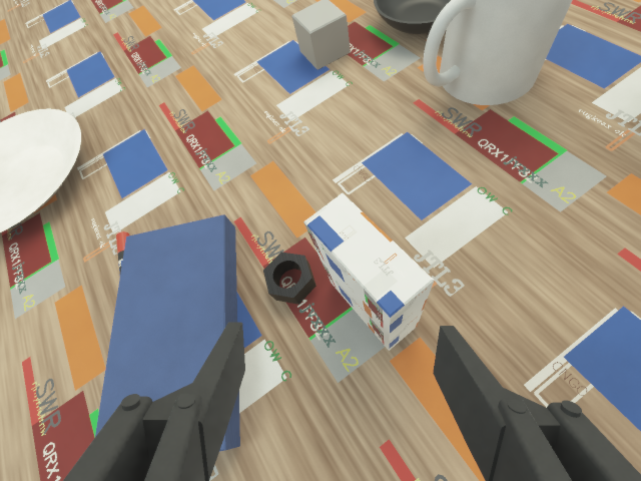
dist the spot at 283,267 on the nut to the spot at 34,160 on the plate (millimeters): 329
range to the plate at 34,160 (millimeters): 364
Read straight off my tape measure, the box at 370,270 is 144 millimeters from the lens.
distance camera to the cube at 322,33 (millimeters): 322
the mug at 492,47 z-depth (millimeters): 247
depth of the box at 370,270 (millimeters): 144
